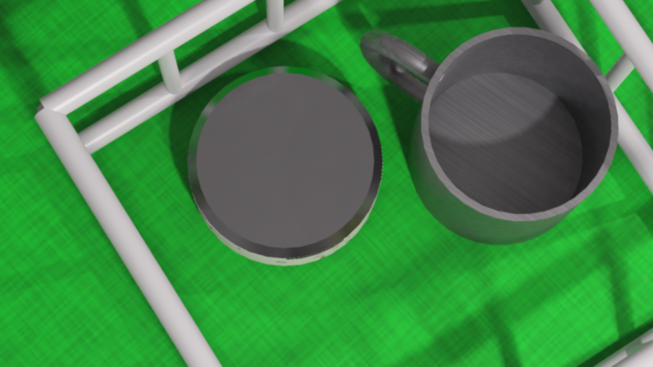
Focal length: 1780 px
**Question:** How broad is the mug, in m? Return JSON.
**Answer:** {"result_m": 0.093}

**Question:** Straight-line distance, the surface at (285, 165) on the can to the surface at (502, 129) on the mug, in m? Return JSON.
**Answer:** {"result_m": 0.105}

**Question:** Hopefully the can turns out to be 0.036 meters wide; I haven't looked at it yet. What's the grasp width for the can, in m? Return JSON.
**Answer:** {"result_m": 0.084}

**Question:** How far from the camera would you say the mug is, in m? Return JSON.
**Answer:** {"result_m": 0.808}

